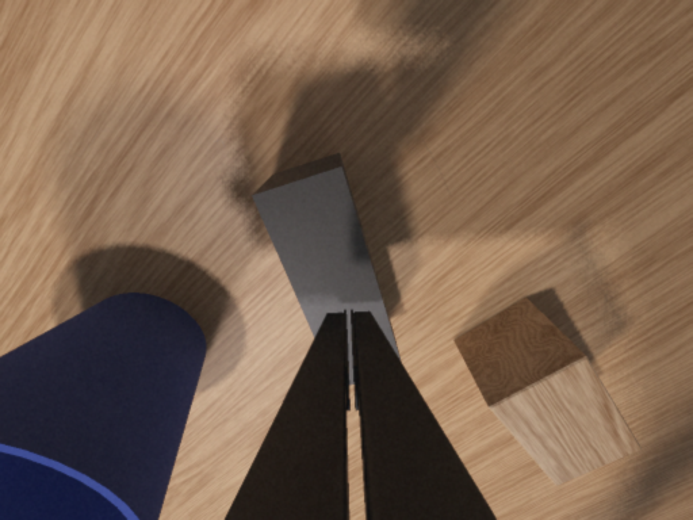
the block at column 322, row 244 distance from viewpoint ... 10.8 cm
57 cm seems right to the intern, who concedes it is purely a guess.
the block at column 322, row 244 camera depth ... 10.8 cm
